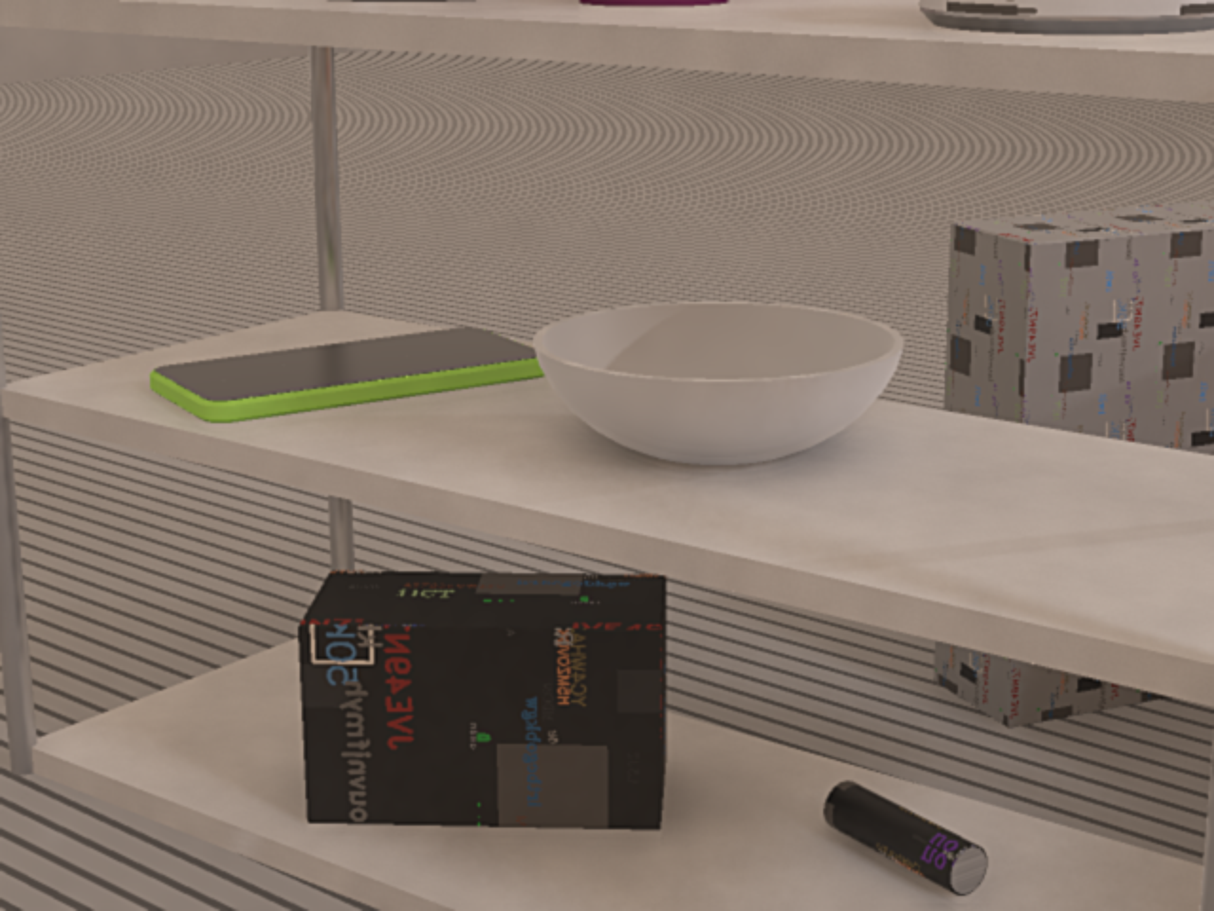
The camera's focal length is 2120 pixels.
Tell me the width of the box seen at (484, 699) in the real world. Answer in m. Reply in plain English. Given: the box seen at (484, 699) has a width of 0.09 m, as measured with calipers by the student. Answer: It's 0.09 m.
